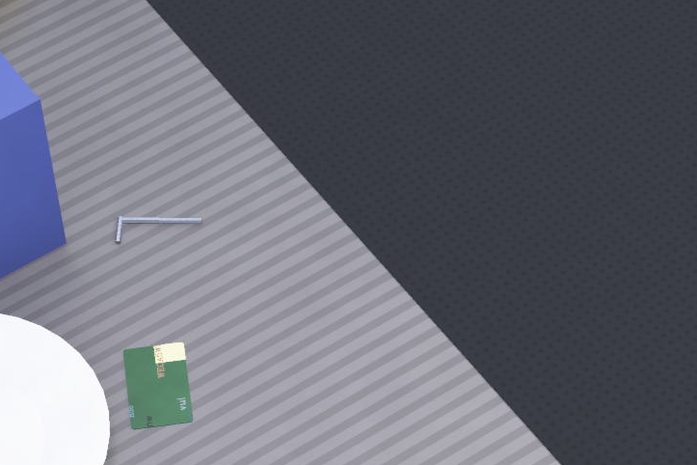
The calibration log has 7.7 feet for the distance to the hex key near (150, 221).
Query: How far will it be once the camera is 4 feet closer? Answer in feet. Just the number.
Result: 3.7
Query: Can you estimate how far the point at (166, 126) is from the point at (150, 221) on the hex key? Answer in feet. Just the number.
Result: 0.4
